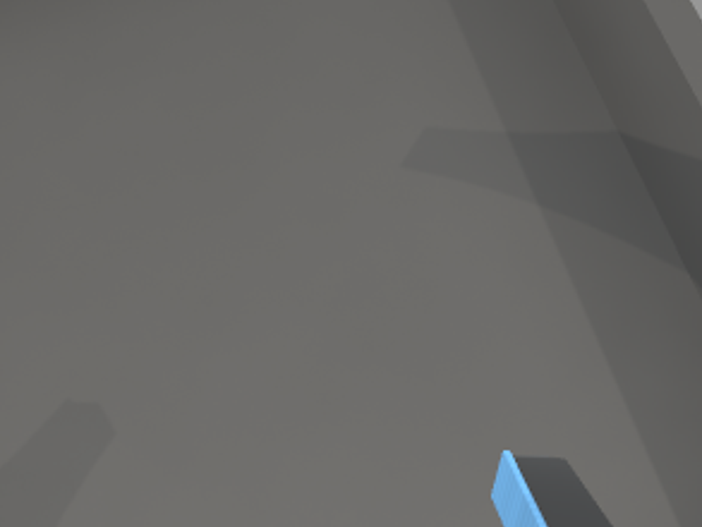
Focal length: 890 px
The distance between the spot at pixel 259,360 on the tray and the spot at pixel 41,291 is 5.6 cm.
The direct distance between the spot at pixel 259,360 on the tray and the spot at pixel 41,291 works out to 5.6 cm.
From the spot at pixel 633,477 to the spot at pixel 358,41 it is 11.9 cm.
